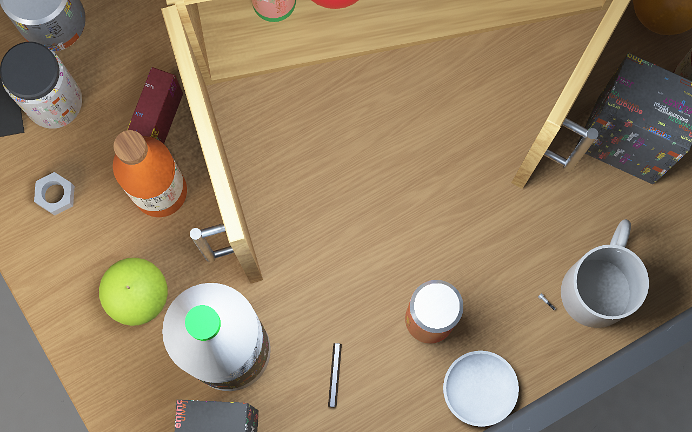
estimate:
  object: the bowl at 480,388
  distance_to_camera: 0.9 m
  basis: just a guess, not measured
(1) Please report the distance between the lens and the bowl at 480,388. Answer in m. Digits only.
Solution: 1.6
